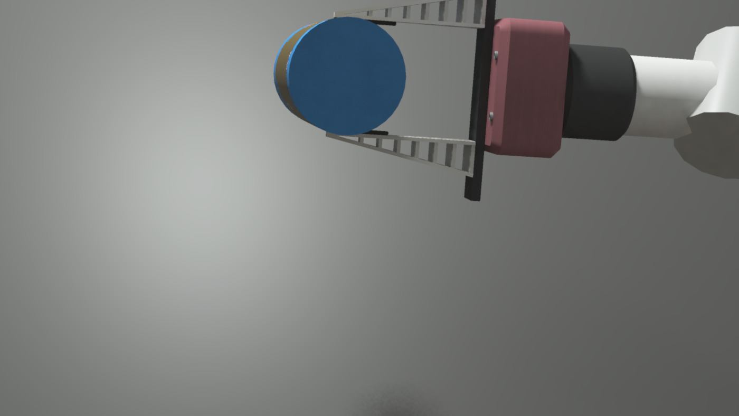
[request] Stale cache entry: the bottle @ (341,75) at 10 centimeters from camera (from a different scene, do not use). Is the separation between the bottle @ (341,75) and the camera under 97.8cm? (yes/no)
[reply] Yes.
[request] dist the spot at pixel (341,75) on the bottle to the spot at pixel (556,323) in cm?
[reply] About 34.5cm.
